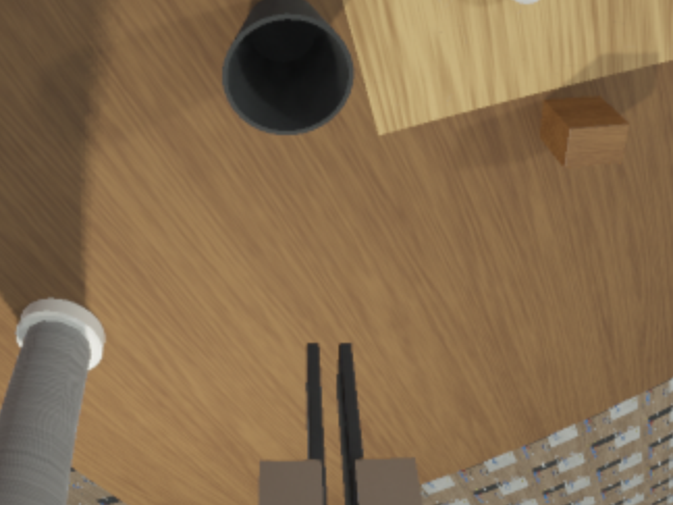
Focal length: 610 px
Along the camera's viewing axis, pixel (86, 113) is 42.7cm out.
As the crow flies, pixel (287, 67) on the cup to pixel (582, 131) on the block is 22.5cm.
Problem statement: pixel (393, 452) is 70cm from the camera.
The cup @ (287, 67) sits 38.1cm from the camera.
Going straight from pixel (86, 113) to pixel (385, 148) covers 21.9cm.
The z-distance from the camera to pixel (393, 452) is 70cm.
